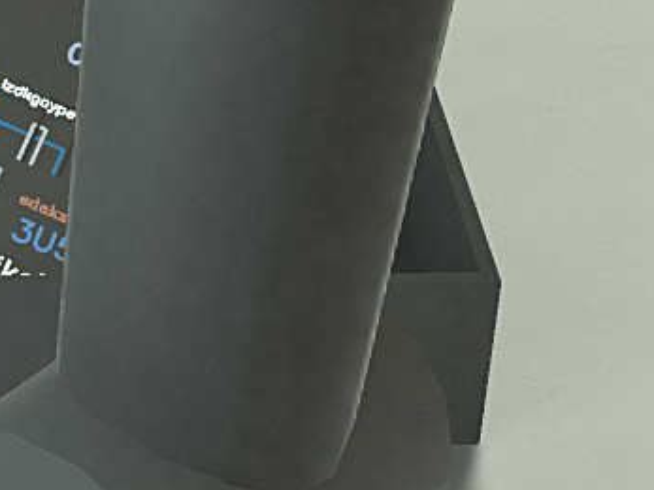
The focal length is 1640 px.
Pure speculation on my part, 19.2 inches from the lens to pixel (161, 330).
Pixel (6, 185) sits 25.6 inches from the camera.
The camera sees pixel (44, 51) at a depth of 26.8 inches.
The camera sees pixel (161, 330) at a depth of 13.5 inches.
